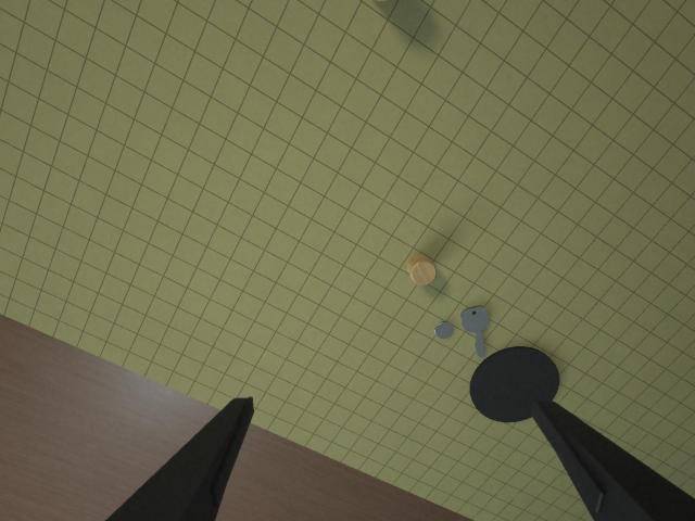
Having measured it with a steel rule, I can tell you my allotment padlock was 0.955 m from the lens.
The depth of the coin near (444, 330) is 0.337 m.
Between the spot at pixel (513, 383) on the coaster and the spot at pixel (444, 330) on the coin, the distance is 0.096 m.
